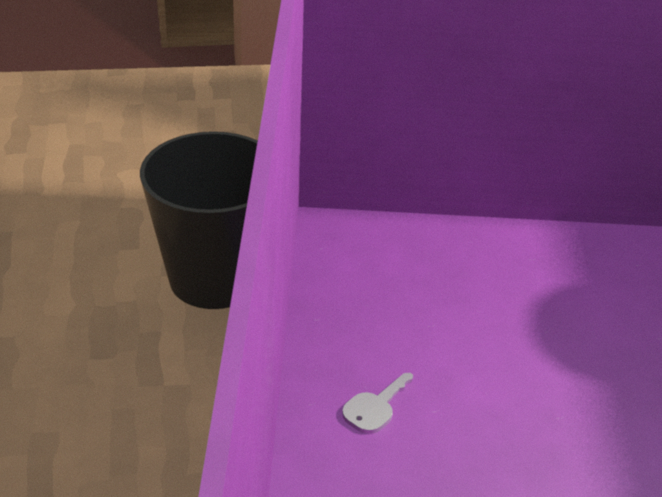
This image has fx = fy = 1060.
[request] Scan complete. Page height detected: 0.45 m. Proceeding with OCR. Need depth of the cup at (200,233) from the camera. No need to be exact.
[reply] 0.65 m, roughly.
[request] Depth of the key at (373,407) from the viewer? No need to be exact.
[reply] 0.63 m or so.
